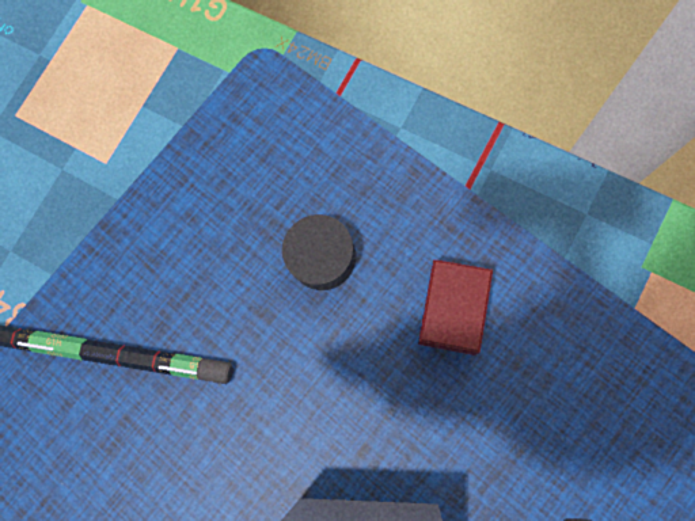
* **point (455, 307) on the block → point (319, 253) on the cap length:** 6.6 cm
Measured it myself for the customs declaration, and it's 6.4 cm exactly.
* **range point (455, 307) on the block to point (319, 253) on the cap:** 6.4 cm
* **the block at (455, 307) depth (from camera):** 24.6 cm
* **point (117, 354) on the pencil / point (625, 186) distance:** 24.9 cm
